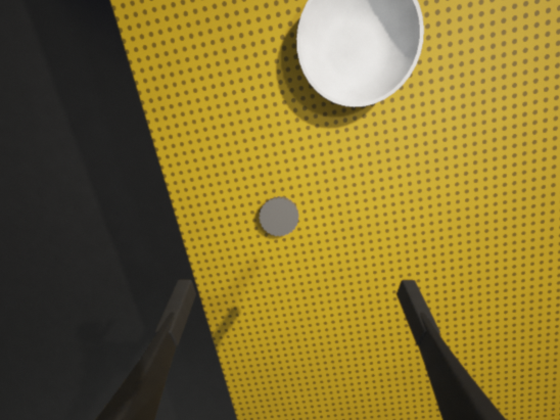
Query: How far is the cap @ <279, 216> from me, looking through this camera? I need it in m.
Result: 0.302 m
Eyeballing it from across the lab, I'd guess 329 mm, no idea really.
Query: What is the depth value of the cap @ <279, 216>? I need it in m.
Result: 0.302 m
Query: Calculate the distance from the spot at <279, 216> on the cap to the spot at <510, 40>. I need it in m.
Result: 0.297 m
